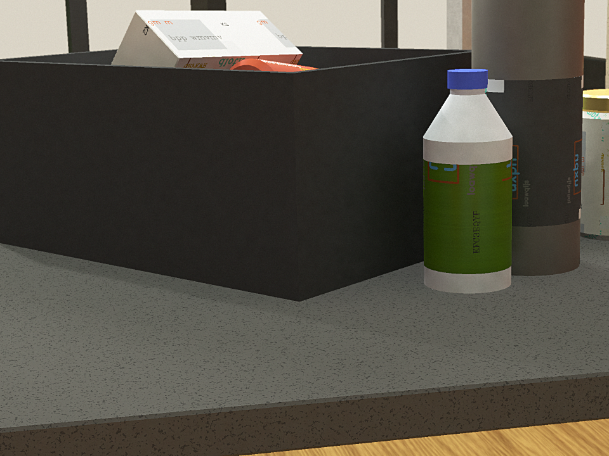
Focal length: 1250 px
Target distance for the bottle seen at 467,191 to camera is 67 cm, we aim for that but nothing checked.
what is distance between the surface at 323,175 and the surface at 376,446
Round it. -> 177 cm
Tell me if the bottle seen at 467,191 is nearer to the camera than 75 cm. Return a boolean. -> false
